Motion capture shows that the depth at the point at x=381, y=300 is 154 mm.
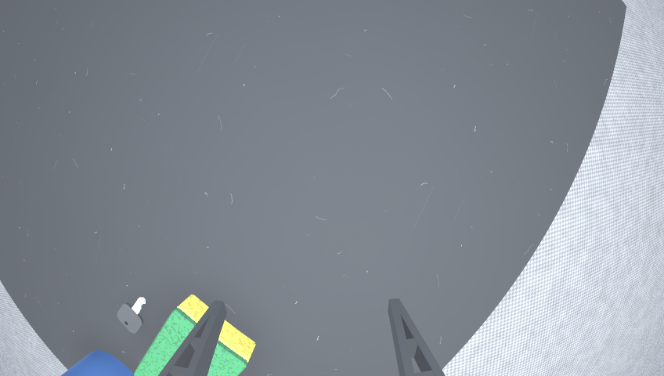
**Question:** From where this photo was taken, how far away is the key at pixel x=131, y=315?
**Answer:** 153 mm.

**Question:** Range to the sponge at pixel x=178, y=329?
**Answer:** 130 mm.

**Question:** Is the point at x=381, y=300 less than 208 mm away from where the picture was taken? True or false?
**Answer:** True.

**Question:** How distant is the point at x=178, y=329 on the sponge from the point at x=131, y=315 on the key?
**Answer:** 58 mm.

